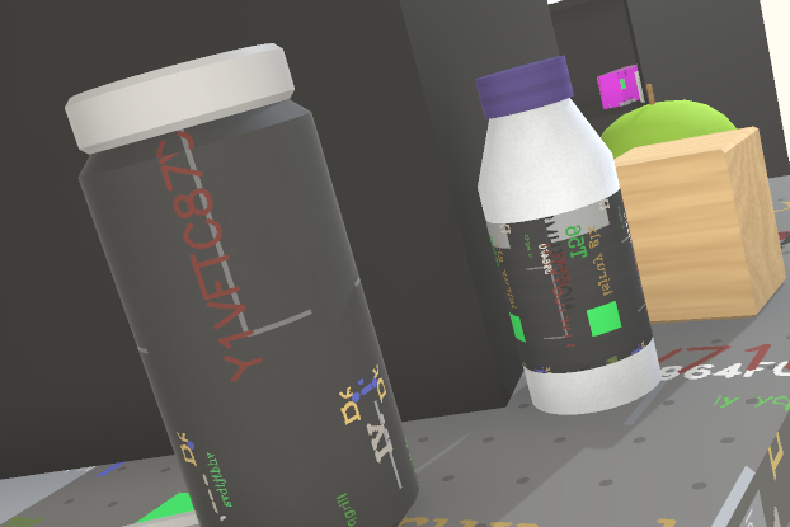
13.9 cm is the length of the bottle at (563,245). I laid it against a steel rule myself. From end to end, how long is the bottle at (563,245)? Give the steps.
Physical size = 13.9 cm (as stated)
Answer: 13.9 cm
